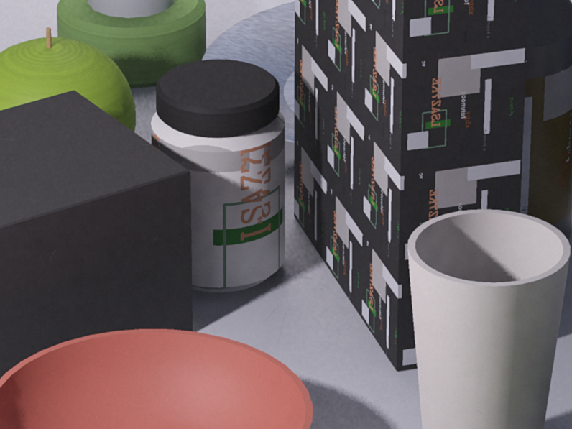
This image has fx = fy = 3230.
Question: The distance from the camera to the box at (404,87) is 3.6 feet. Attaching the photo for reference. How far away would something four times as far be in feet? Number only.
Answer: 14.4

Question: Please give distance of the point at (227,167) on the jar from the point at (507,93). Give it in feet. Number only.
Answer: 0.4

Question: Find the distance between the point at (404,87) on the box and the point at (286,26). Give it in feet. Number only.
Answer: 1

